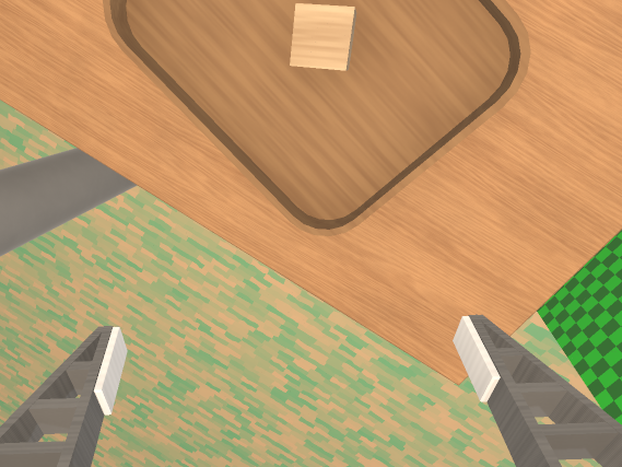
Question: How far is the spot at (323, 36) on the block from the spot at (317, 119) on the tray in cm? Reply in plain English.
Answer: A string stretched from the spot at (323, 36) on the block to the spot at (317, 119) on the tray would measure 6.6 cm.

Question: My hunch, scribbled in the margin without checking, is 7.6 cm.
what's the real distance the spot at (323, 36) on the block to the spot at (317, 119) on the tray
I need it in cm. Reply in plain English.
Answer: The 3D distance between the spot at (323, 36) on the block and the spot at (317, 119) on the tray comes to 6.6 cm.

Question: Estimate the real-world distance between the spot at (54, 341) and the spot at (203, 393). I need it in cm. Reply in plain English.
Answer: Going straight from the spot at (54, 341) to the spot at (203, 393) covers 62.3 cm.

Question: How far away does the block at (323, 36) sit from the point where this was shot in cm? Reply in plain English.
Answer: Seen from the camera, the block at (323, 36) lies at a depth of 28 cm.

